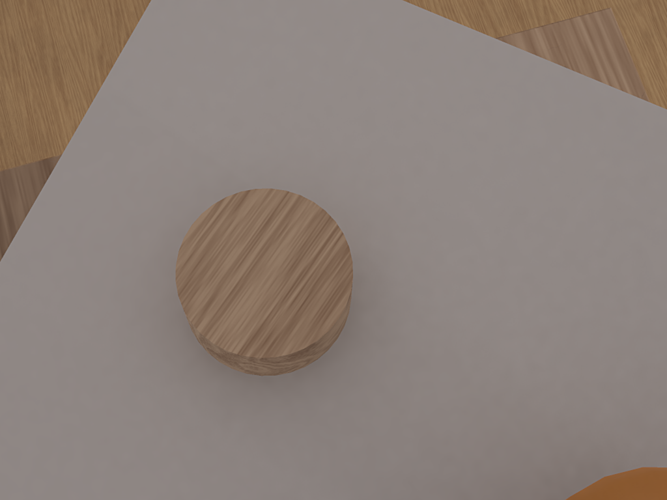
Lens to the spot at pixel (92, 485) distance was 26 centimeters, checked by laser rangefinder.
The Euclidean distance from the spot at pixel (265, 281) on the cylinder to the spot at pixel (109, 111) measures 6.2 centimeters.
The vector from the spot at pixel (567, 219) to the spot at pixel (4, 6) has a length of 137.8 centimeters.
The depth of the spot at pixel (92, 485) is 26 centimeters.
